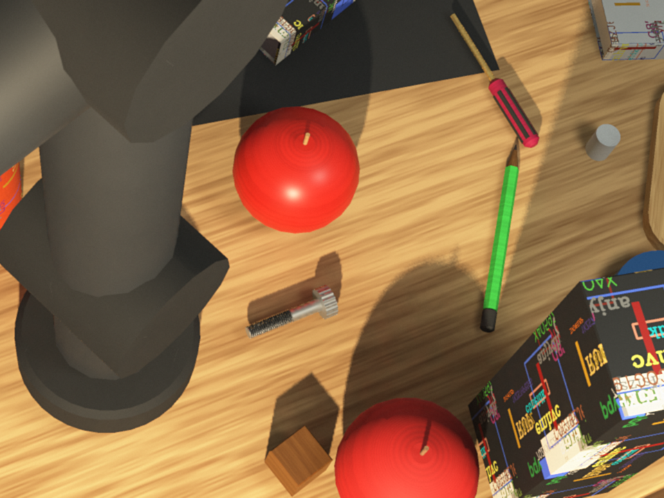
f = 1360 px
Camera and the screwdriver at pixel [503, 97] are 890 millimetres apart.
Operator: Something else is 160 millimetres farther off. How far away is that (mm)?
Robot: 1050
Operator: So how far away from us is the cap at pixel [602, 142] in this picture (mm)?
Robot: 878
